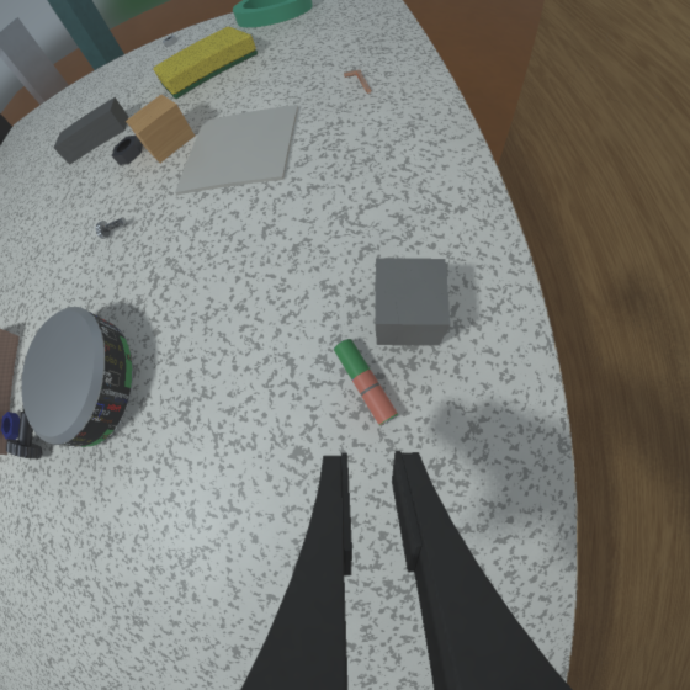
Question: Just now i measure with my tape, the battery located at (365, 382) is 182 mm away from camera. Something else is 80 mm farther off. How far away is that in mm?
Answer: 262 mm.

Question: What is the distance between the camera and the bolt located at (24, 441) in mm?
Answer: 187 mm.

